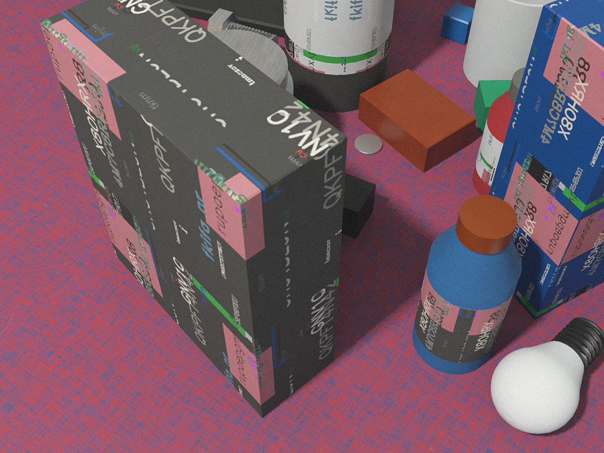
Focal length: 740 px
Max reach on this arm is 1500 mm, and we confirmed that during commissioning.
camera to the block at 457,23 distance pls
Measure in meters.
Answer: 0.668 m
